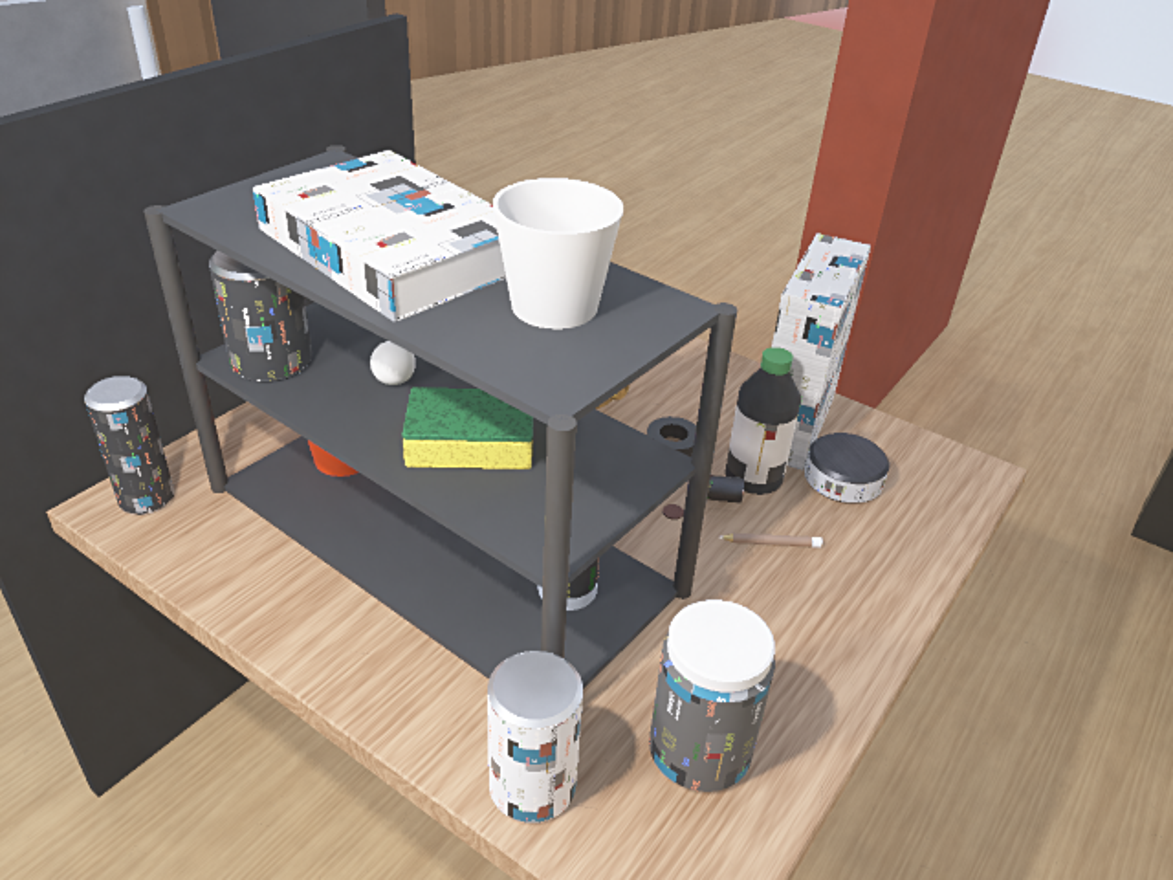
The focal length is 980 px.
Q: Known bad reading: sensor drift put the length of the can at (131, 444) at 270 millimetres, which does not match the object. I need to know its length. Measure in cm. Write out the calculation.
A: Depth ≈ 93.6 cm
Endpoints: (110, 379), (153, 512)
Span in pixels = √((153 - 110)² + (512 - 379)²) = 140 px
Real span = depth · span in pixels / focal length = 93.6 · 140 / 980 = 13.4 cm
